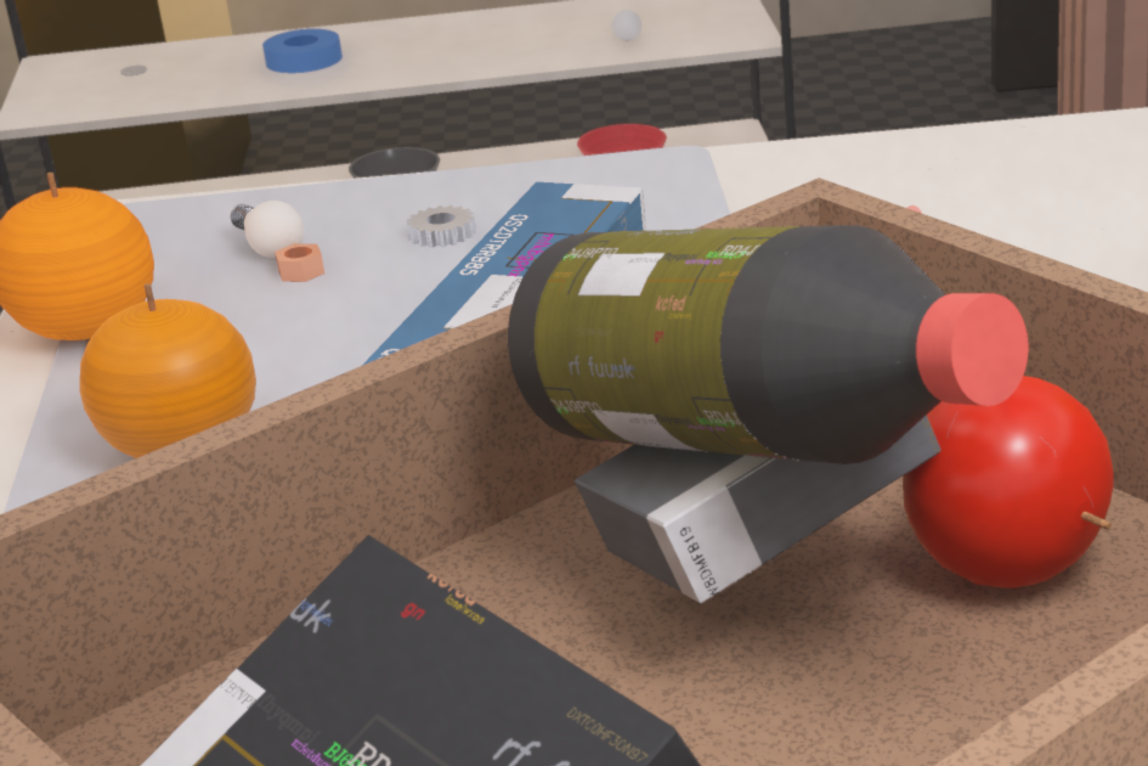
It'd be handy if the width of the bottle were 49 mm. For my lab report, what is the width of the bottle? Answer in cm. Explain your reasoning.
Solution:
Depth ~ 60.5 cm
Opposite edges: (767, 227), (767, 456)
Apparent span = 456 - 227 = 229 px
Focal length ~ 2100 px
Actual span = depth * apparent span / focal length = 60.5 * 229 / 2100 = 6.6 cm
